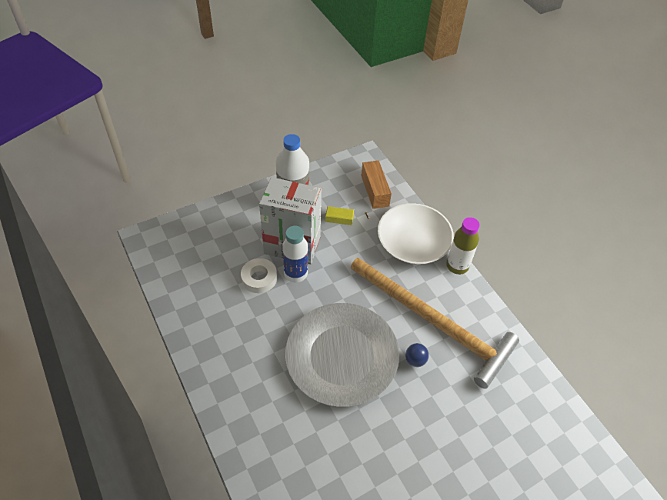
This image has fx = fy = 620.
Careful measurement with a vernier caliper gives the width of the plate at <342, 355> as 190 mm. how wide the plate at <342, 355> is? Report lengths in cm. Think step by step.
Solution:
Physical size = 19.0 cm (given)
No estimate is needed, so the answer is 19.0 cm.
